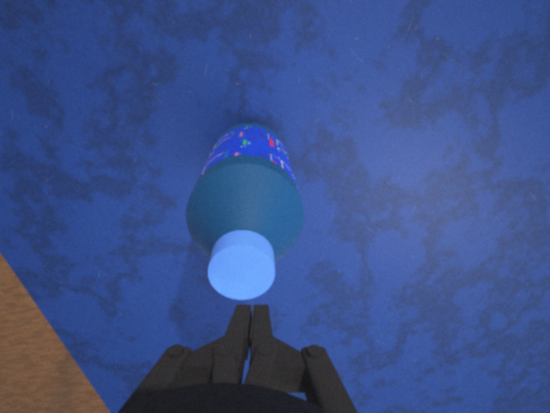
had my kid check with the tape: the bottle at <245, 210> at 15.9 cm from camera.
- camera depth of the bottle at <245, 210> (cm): 15.9
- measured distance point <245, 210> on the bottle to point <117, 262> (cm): 24
